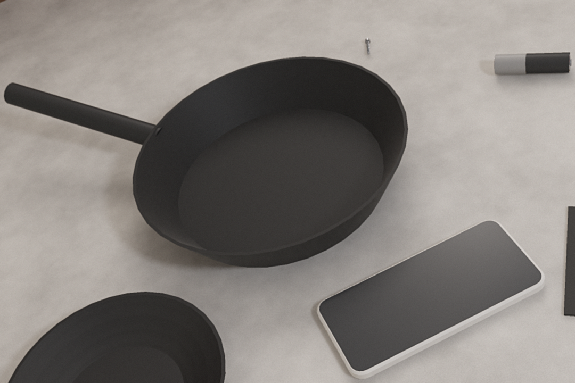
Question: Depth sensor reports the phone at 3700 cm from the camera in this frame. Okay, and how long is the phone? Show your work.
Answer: 3700 cm can't be right, so I'll go by the picture.
Distance ~ 62.4 cm
Endpoints: (334, 344), (523, 250)
Size in the image = sqrt((523 - 334)**2 + (344 - 250)**2) = 211 px
Focal length ~ 860 px
Actual size = distance * size in the image / focal length = 62.4 * 211 / 860 = 15.3 cm
